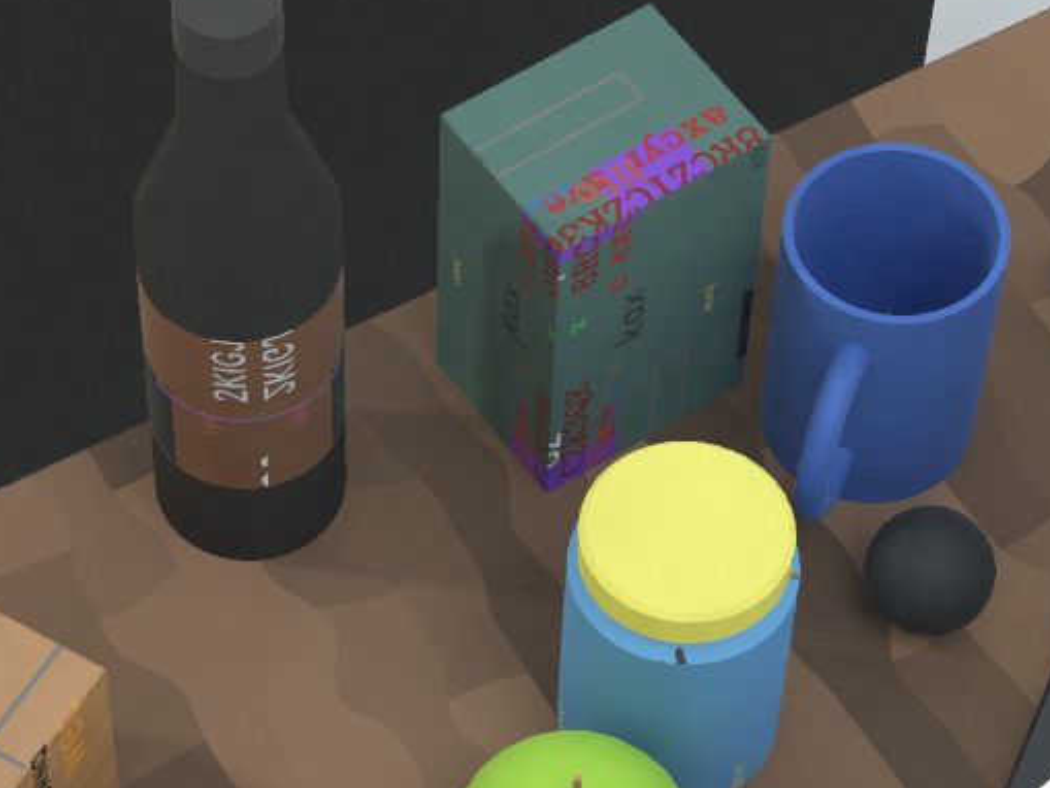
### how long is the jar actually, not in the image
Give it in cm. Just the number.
9.6

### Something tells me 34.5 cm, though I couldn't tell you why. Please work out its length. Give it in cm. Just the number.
9.6

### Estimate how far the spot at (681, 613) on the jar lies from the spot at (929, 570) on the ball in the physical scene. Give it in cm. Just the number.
12.2

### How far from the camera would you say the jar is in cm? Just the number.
119.6

